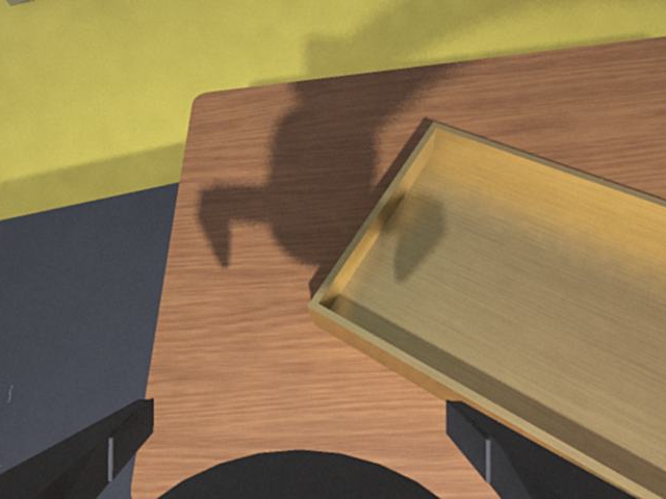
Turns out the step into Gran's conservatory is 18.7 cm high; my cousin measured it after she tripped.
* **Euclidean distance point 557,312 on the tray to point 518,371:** 4.8 cm.
